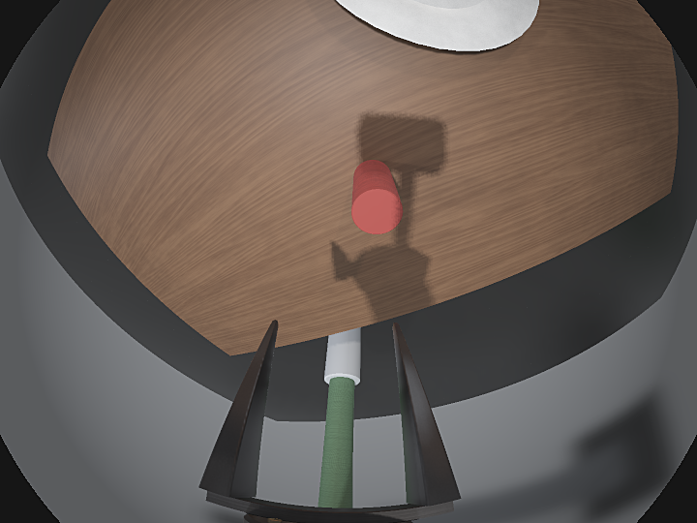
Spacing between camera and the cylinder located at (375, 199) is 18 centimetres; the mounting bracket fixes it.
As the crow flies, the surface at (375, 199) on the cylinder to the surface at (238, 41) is 21.7 centimetres.
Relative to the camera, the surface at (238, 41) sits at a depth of 15.2 centimetres.
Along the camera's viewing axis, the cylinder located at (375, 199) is 18 centimetres out.
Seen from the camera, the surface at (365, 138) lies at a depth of 22.5 centimetres.
